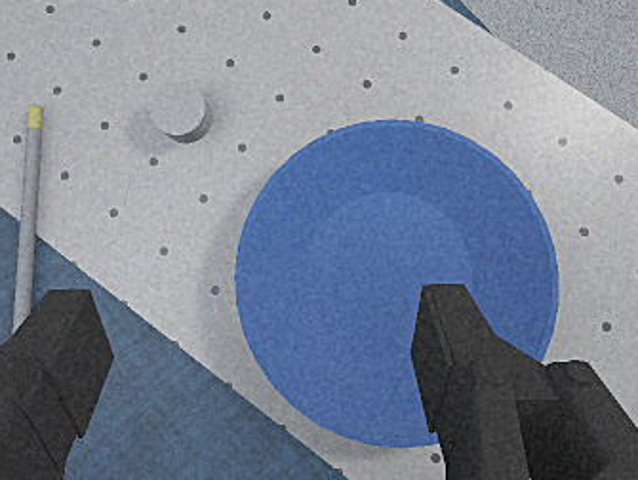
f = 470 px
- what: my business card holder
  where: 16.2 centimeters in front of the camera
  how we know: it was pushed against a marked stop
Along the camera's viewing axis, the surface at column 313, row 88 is 23.7 centimeters out.
